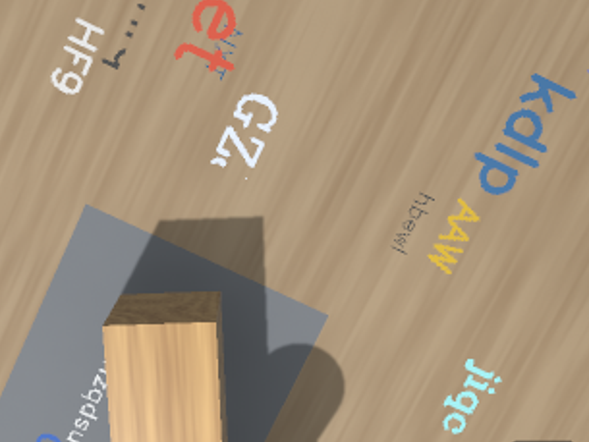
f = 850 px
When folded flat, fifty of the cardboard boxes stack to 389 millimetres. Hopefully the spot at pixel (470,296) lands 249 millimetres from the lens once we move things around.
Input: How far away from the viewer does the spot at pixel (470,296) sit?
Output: 298 millimetres.
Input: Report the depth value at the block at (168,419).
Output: 264 millimetres.
